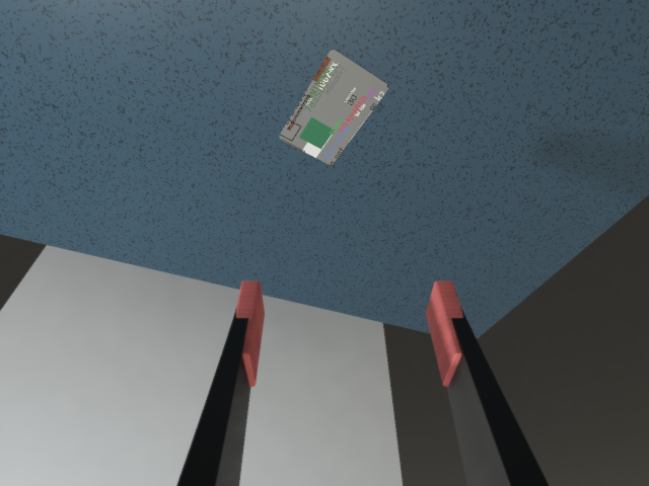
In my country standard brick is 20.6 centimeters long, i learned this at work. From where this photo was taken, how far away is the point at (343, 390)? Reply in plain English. Roughly 74.1 centimeters from the viewpoint.
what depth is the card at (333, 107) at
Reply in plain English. Maybe 32.5 centimeters.
